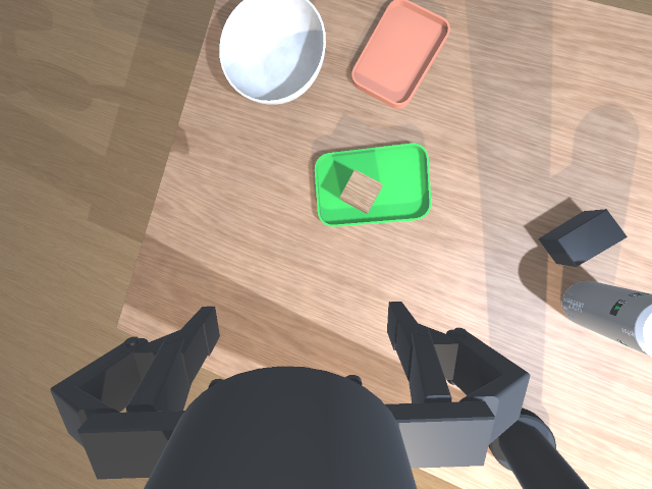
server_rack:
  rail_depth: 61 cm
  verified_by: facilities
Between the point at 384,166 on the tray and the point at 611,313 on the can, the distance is 33 cm.
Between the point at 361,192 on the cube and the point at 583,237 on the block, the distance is 30 cm.
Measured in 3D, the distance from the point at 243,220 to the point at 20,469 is 257 cm.
